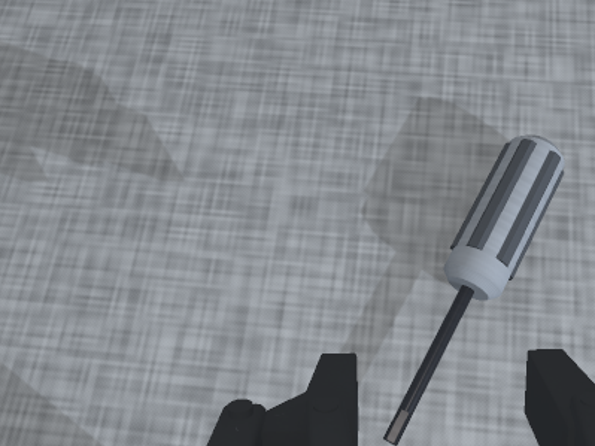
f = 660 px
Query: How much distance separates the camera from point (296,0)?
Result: roughly 276 millimetres
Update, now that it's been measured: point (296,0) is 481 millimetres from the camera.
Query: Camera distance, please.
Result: 481 millimetres
